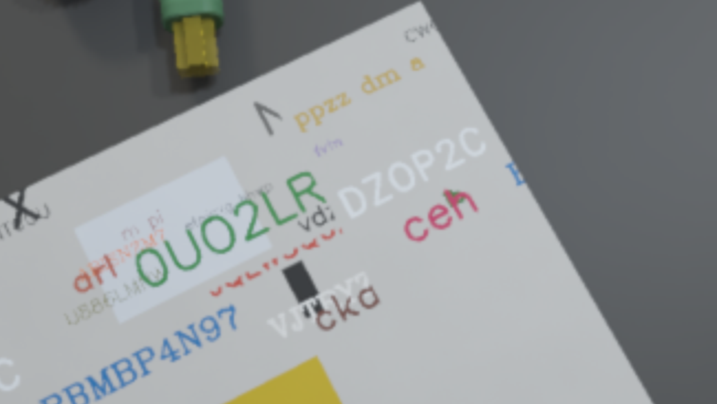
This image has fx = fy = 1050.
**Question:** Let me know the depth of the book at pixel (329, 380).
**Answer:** 0.275 m or so.

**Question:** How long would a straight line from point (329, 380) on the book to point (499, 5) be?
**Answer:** Just about 0.129 m.

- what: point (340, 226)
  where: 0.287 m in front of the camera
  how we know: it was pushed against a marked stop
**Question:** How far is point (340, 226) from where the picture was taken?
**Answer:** You said it's 0.287 m.

